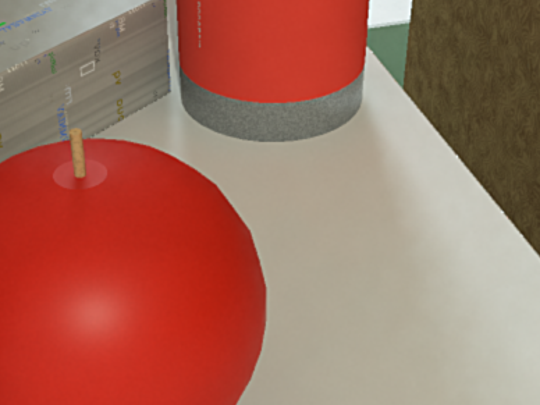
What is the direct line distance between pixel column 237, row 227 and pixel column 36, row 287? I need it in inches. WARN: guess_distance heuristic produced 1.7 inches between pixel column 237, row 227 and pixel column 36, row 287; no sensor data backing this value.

around 1.9 inches

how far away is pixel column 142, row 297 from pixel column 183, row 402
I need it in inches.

around 1 inch

